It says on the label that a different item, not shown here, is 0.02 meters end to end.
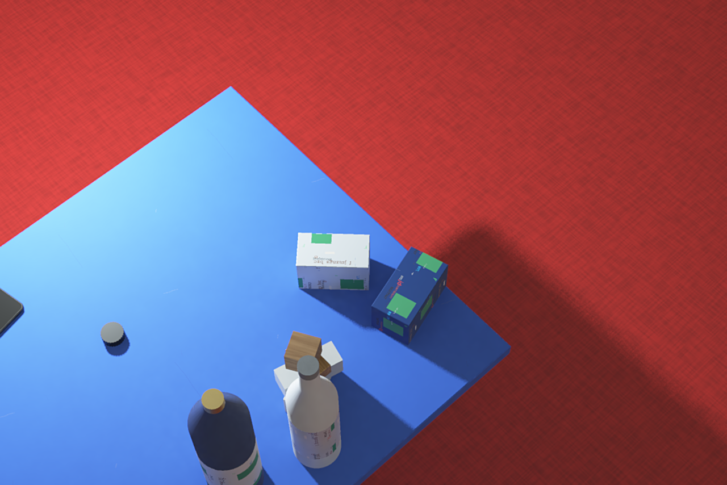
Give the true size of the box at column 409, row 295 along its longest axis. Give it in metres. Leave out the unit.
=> 0.15
